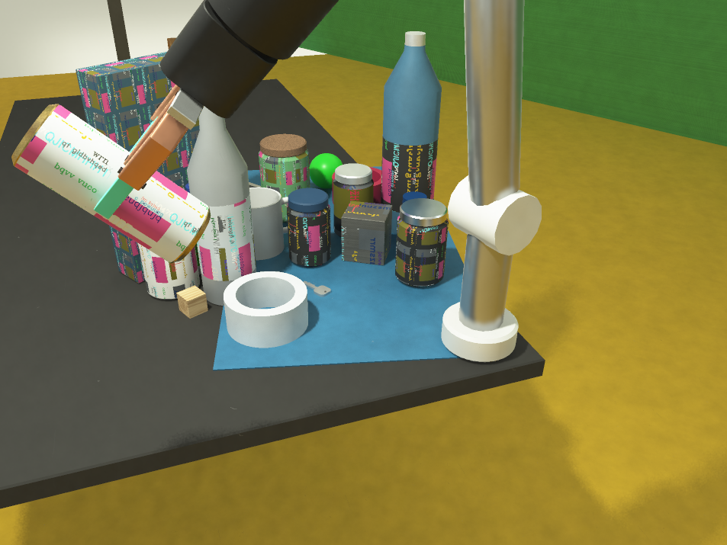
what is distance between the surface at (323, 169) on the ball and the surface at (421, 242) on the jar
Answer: Looks like 36.8 cm.
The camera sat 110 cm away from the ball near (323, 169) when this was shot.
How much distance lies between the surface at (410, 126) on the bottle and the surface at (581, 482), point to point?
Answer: 94.8 cm
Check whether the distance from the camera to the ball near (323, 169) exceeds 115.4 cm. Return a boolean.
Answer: False
